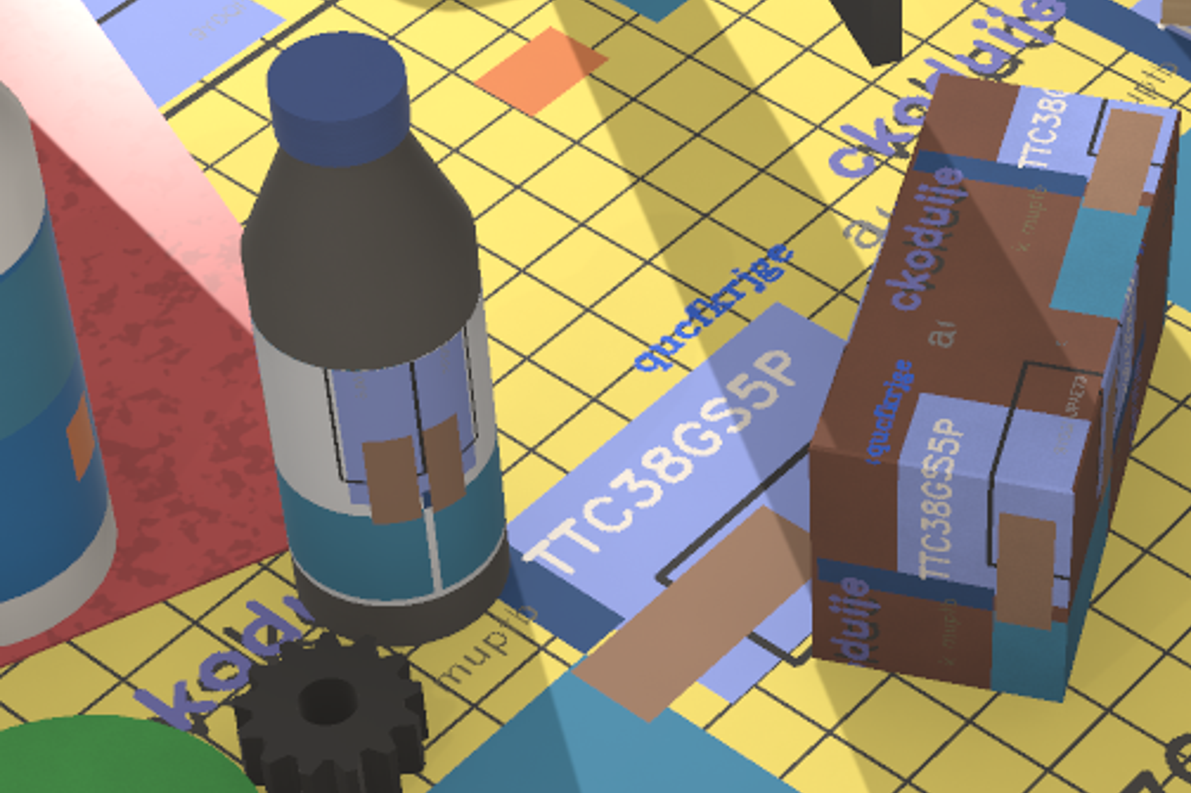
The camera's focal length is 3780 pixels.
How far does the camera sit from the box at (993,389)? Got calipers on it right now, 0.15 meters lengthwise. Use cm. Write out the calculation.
Real size = 15.0 cm (your figure)
Edges: (909, 675), (1066, 92)
Size in the image = √((1066 - 909)² + (675 - 92)²) = 604 px
Distance from the camera = focal length · real size / size in the image = 3780 · 15.0 / 604 = 93.9 cm
